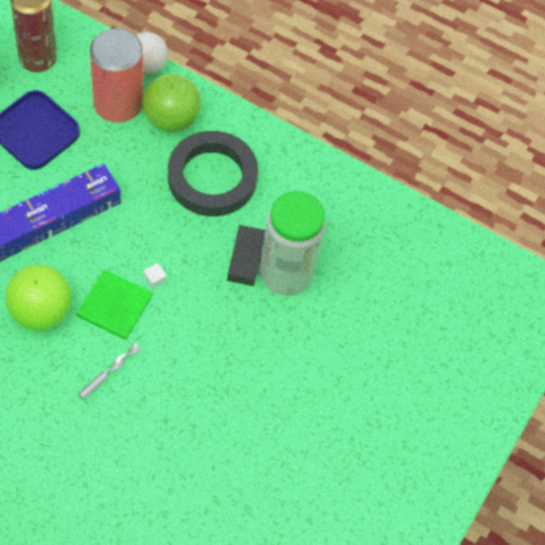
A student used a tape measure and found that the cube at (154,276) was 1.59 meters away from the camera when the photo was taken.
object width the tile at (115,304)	0.07 meters.
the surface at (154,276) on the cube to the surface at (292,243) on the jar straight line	0.19 meters.
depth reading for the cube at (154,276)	1.59 meters.
